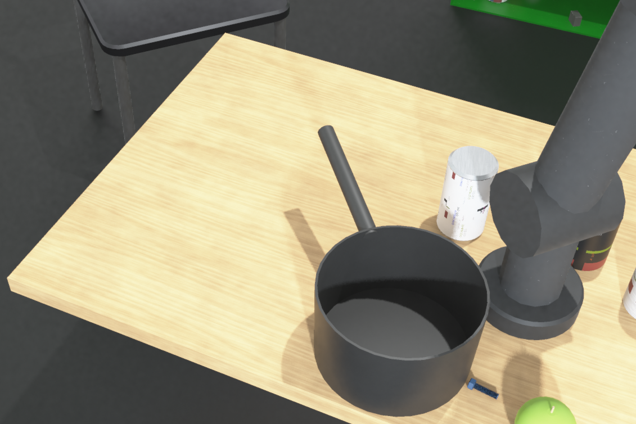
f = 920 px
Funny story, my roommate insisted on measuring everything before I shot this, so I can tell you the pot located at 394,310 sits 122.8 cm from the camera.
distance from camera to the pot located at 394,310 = 122.8 cm
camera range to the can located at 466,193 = 125.6 cm
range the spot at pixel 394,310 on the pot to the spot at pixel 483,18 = 204.7 cm
